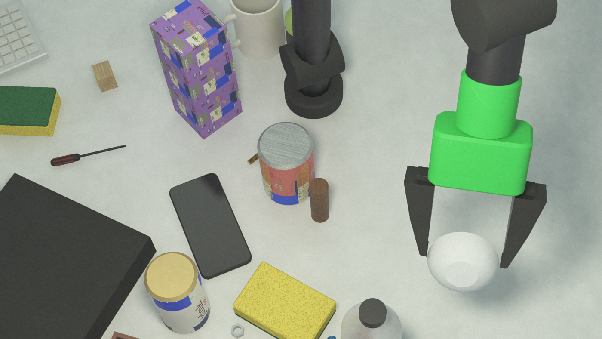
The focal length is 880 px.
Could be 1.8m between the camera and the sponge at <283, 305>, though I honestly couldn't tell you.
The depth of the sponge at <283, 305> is 1.138m.
